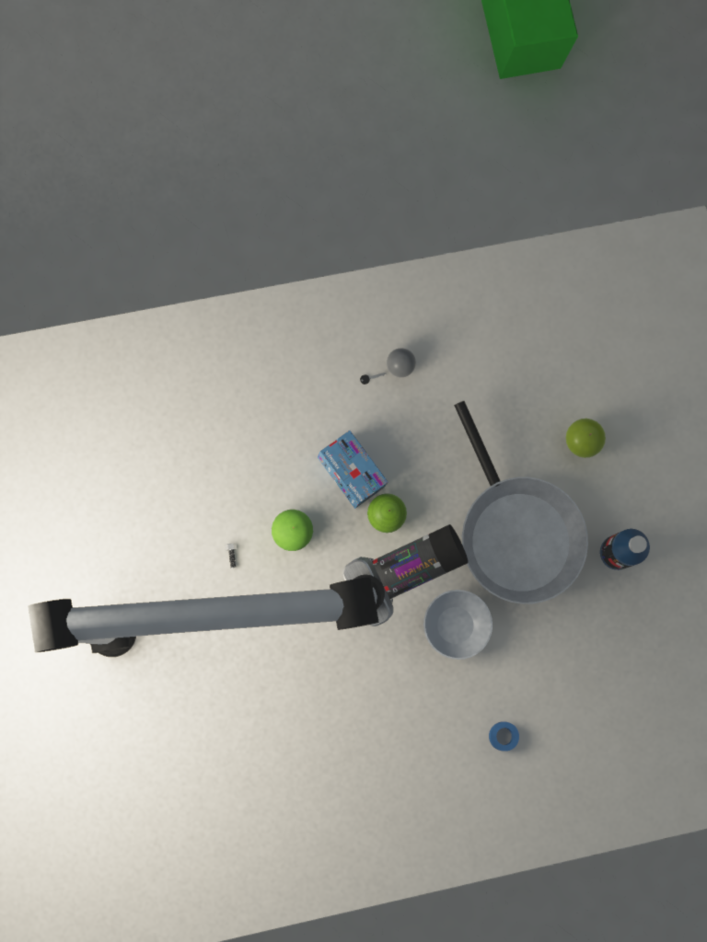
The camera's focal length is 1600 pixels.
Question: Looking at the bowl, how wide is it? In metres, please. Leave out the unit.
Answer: 0.13

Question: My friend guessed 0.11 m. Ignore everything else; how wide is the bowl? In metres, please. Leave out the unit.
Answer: 0.13

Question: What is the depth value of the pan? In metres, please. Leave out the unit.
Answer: 3.05

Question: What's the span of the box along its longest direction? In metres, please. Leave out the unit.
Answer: 0.12

